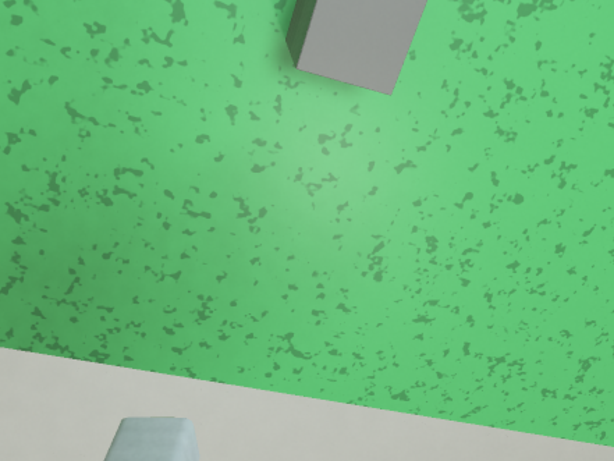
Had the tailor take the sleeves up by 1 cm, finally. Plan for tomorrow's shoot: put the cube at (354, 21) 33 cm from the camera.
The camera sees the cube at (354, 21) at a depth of 24 cm.
